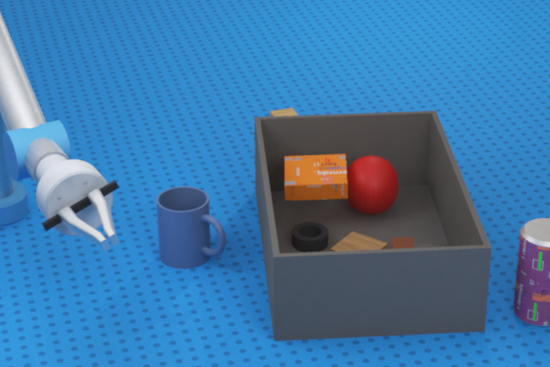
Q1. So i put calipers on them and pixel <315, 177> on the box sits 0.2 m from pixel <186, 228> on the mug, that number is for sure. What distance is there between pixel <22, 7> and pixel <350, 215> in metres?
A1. A string stretched from pixel <22, 7> to pixel <350, 215> would measure 1 m.

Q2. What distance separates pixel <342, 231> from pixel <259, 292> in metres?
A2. Going straight from pixel <342, 231> to pixel <259, 292> covers 0.19 m.

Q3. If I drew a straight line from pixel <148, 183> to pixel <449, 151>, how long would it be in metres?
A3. The straight-line distance between pixel <148, 183> and pixel <449, 151> is 0.46 m.

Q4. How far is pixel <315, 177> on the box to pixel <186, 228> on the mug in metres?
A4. The 3D distance between pixel <315, 177> on the box and pixel <186, 228> on the mug comes to 0.2 m.

